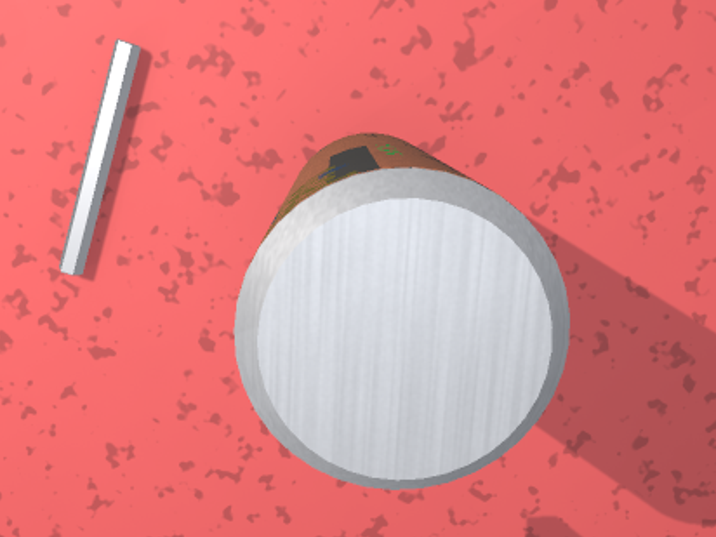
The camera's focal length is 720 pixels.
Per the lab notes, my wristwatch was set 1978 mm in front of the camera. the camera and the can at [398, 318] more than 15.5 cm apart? no
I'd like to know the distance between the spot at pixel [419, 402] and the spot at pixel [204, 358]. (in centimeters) 15.2 cm
